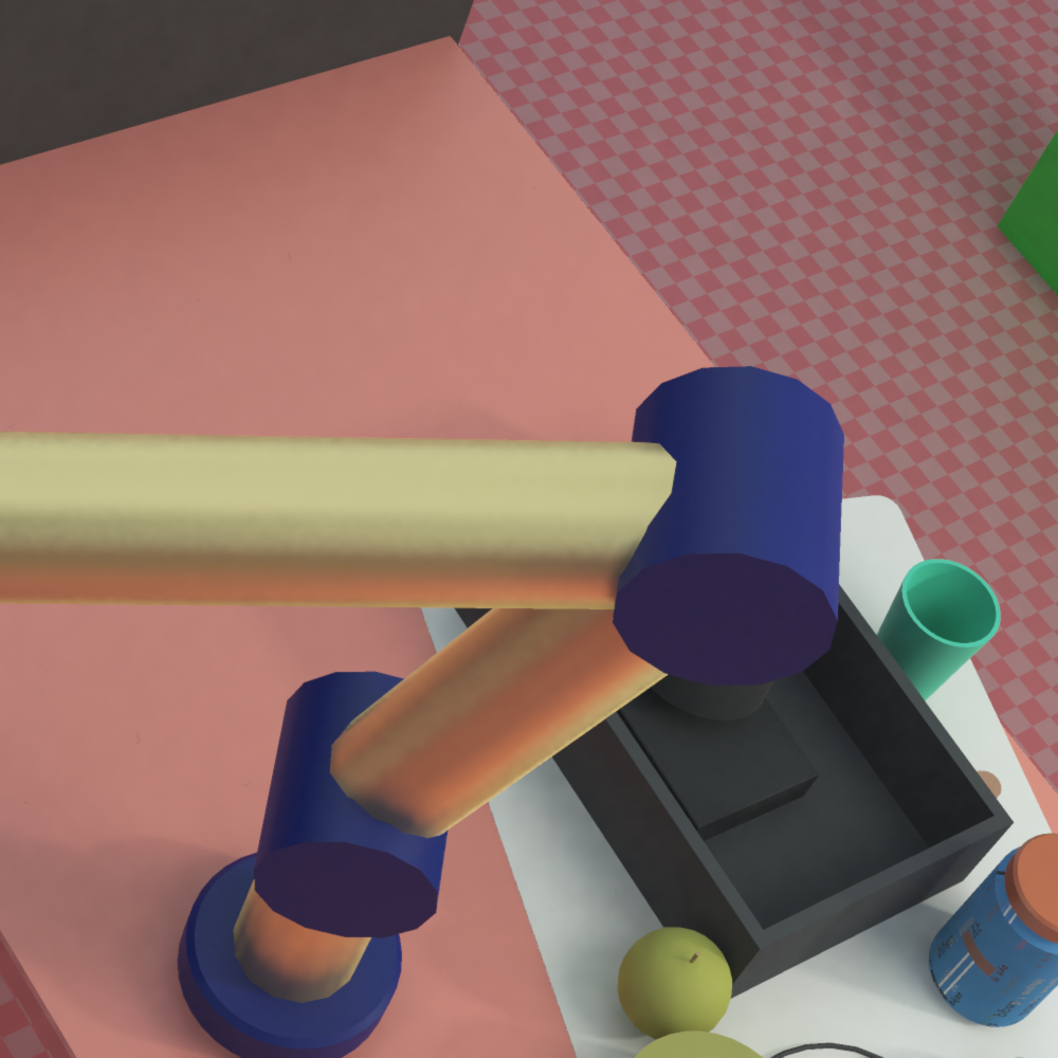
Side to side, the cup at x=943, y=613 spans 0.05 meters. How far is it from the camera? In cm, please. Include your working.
True span ≈ 5.0 cm (your figure)
Opposite edges: (894, 657), (979, 576)
Span in the image = sqrt((979 - 894)^2 + (657 - 576)^2) = 117 px
Focal length ≈ 2560 px
Depth = focal length * true span / span in the image = 2560 * 5.0 / 117 = 109.4 cm
